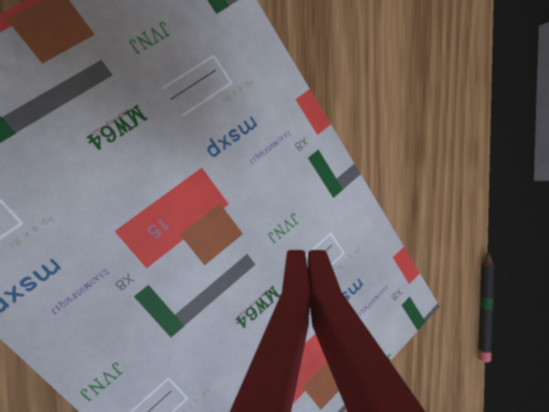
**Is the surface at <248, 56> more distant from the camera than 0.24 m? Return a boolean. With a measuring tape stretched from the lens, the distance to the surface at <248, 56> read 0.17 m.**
false

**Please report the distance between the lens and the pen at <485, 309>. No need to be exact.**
The camera is 0.23 m from the pen at <485, 309>.

